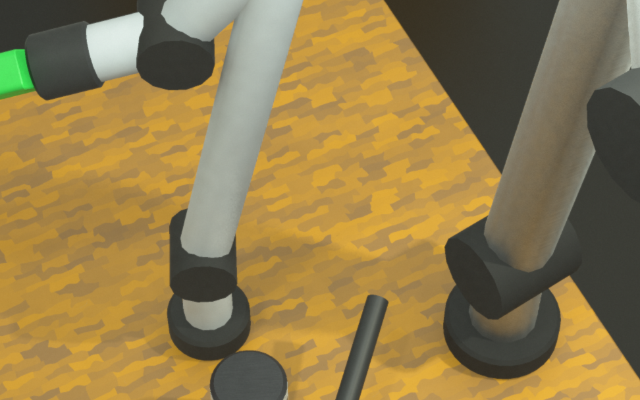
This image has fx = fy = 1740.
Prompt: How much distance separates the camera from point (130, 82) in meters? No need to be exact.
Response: Measured from the camera, point (130, 82) is 2 meters away.

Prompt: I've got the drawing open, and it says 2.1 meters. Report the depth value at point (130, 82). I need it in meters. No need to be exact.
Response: Point (130, 82) is at a depth of 2.1 meters.

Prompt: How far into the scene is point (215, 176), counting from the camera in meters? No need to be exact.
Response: The z-distance from the camera to point (215, 176) is 1.6 meters.

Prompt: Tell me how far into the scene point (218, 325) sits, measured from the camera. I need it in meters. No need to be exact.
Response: The distance from the camera to point (218, 325) is 1.9 meters.

